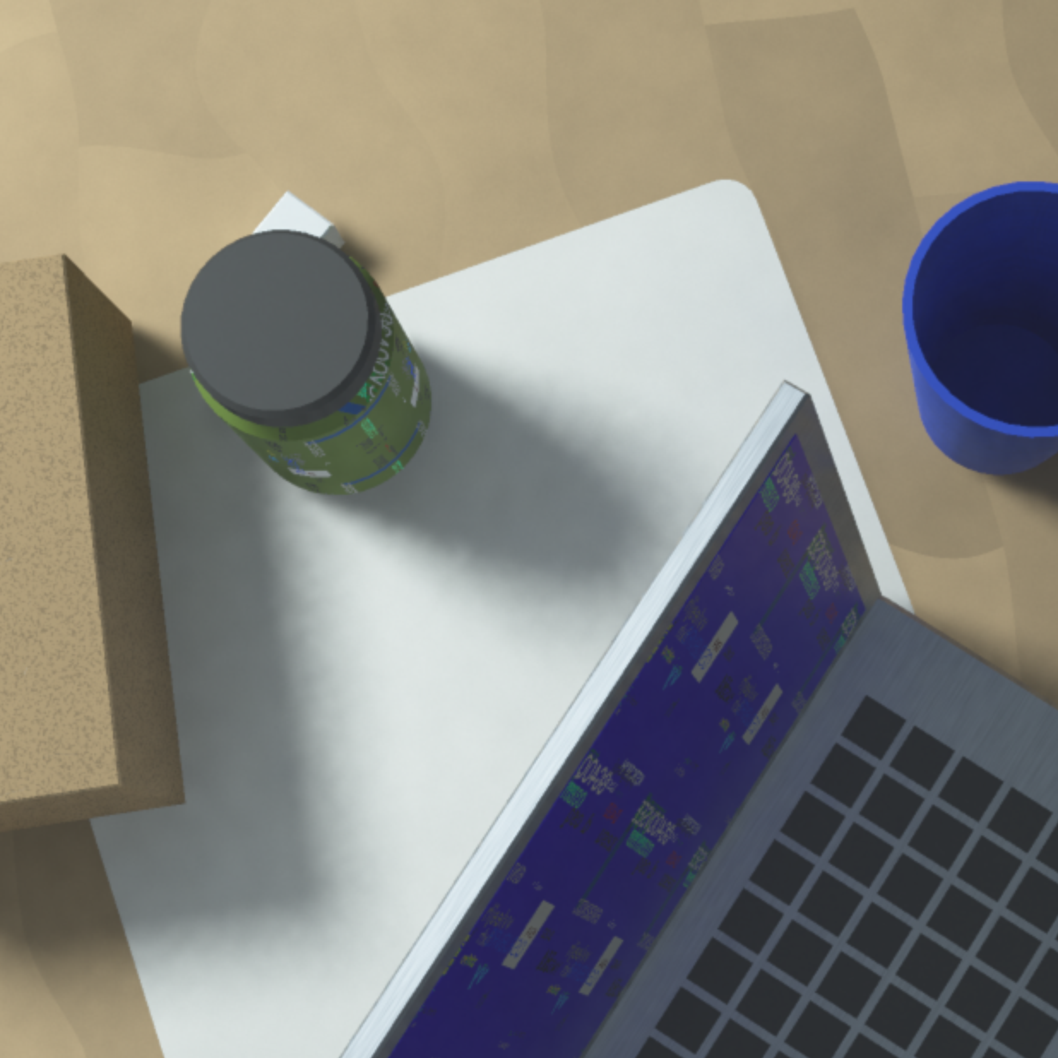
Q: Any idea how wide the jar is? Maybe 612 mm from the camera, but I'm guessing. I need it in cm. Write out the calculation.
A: Depth: about 67.6 cm
Edges: (218, 415), (393, 311)
Apparent size = sqrt((393 - 218)^2 + (415 - 311)^2) = 204 px
Focal length: about 2210 px
Actual size = depth * apparent size / focal length = 67.6 * 204 / 2210 = 6.2 cm
